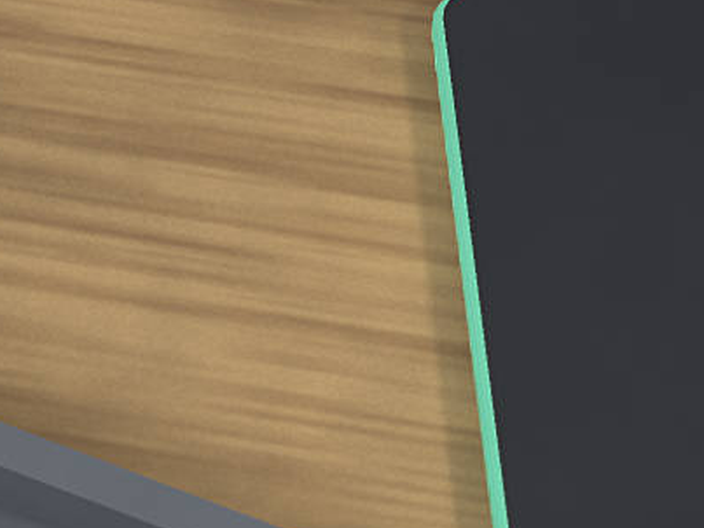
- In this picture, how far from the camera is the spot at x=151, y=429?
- approx. 18.8 in
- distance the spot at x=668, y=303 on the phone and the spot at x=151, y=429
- approx. 3.5 in
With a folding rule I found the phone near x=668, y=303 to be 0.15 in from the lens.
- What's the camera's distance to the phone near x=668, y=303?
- 0.15 in can't be right. It looks like about 18.9 in.
